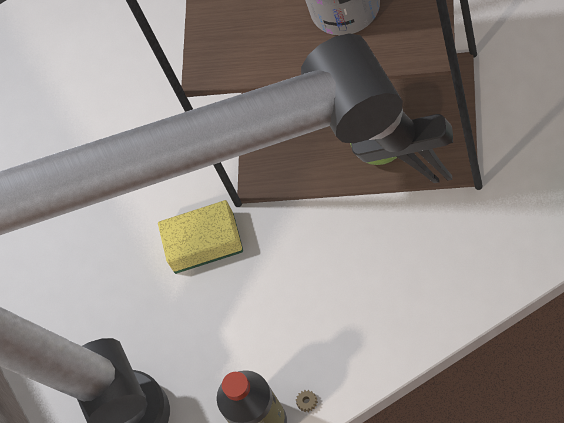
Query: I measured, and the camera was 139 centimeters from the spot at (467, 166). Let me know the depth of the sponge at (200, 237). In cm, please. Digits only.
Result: 139
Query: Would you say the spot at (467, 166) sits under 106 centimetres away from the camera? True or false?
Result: false
